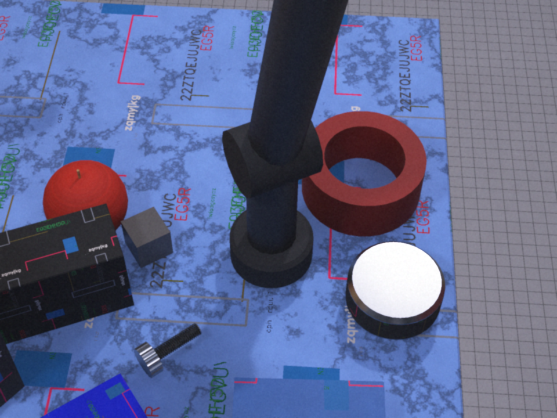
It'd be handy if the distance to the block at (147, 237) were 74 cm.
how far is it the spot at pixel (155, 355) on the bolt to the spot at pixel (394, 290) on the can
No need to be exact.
21 cm

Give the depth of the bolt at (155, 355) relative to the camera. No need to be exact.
79 cm

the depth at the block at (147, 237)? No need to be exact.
85 cm

